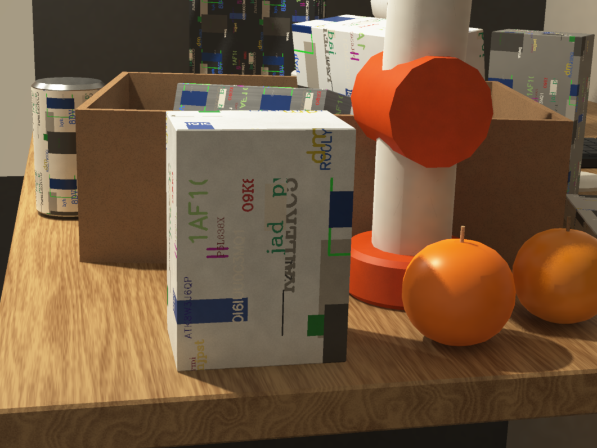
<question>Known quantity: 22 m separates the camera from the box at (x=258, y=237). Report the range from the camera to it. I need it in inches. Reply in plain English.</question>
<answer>It looks closer to 22.5 inches, so I'd double-check that 22 m.</answer>
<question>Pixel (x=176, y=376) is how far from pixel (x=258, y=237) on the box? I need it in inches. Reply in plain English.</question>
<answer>About 3.7 inches.</answer>
